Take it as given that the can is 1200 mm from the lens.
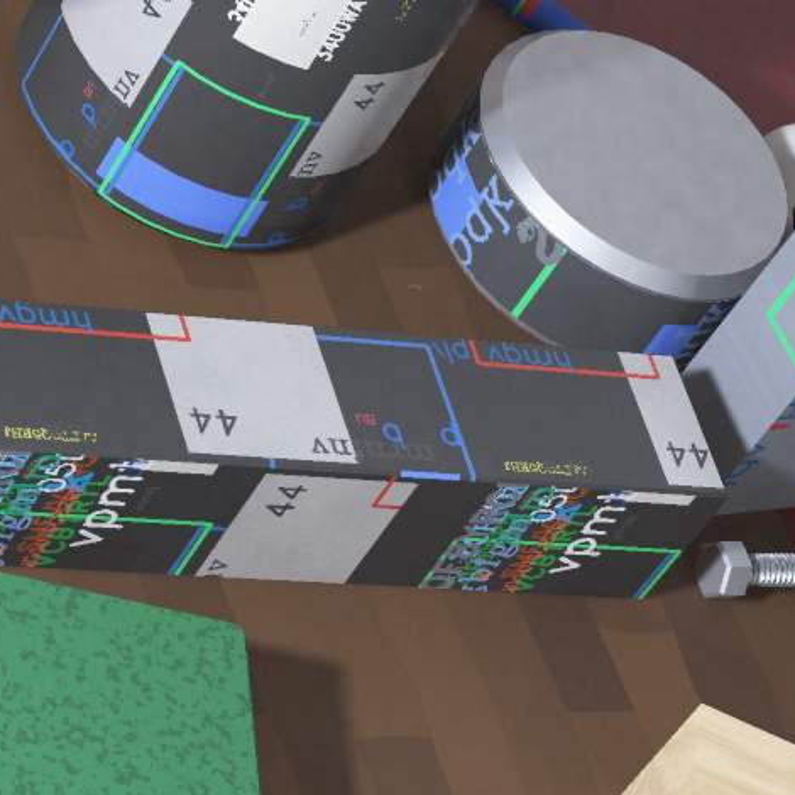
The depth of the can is 1200 mm.
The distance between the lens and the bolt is 1171 mm.
